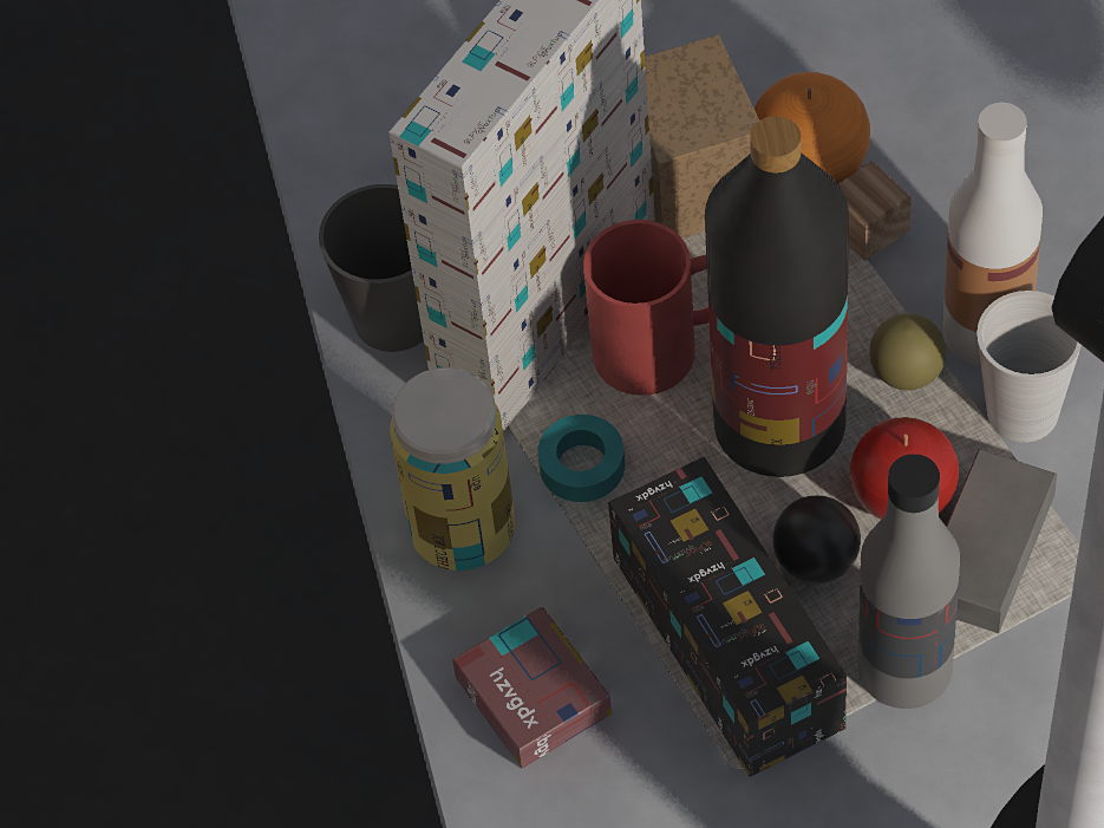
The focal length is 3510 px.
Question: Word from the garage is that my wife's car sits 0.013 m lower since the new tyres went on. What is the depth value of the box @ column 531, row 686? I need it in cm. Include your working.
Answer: True size ≈ 7.1 cm
Edge pixels: (487, 719), (578, 653)
Apparent size = √((578 − 487)² + (719 − 653)²) = 112 px
Distance = focal length × true size ÷ apparent size = 3510 × 7.1 ÷ 112 = 222.5 cm
